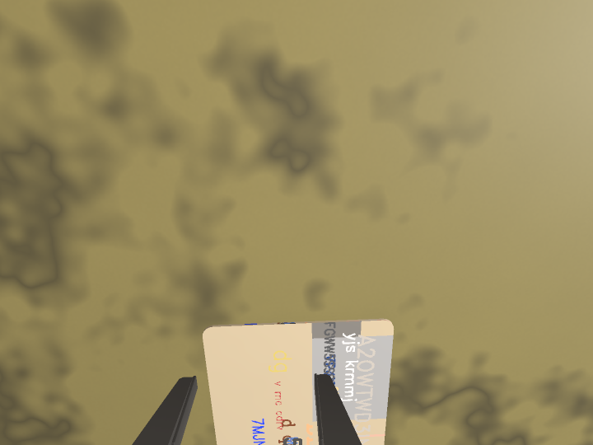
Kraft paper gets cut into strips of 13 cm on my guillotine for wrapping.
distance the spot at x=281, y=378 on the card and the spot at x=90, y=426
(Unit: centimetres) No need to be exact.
6
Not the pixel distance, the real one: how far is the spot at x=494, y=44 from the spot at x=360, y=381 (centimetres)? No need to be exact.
9
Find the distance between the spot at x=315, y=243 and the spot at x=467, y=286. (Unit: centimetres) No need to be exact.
4
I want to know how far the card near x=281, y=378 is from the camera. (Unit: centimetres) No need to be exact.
11
